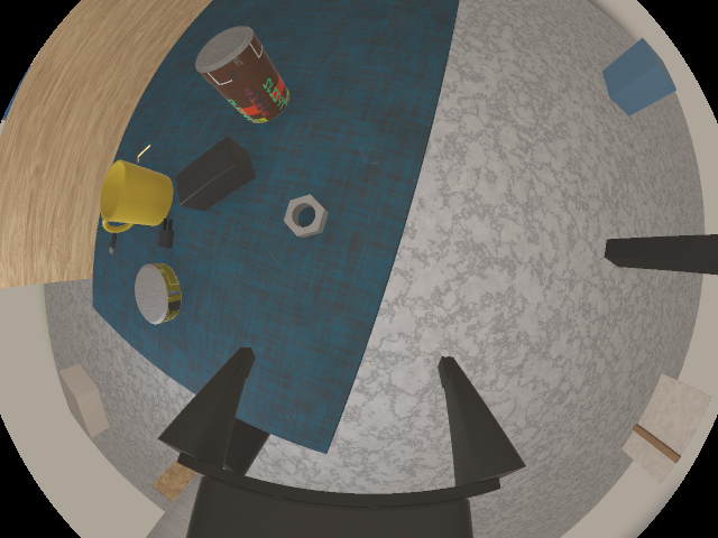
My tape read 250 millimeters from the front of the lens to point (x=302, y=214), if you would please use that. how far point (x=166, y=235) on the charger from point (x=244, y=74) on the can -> Approximately 225 millimeters
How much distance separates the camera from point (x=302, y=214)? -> 250 millimeters
